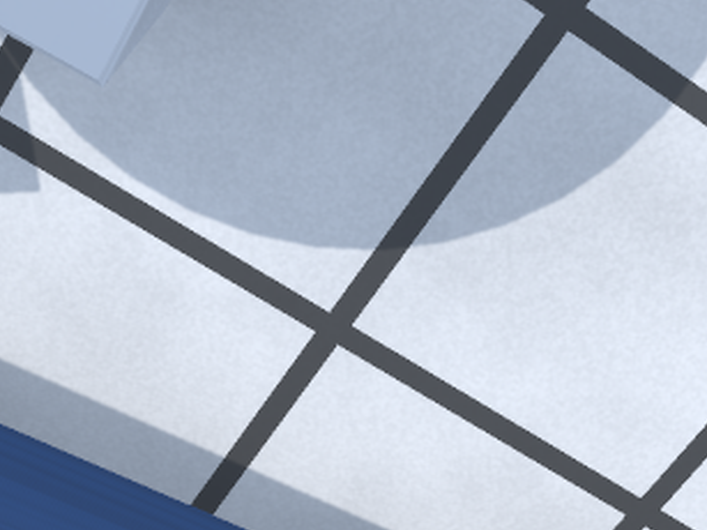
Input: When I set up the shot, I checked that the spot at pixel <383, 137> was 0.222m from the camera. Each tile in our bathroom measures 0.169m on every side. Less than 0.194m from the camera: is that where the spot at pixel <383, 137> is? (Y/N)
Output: N.
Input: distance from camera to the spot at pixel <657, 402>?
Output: 0.239m from the camera.
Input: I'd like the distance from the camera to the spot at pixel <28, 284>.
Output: Depth: 0.238m.
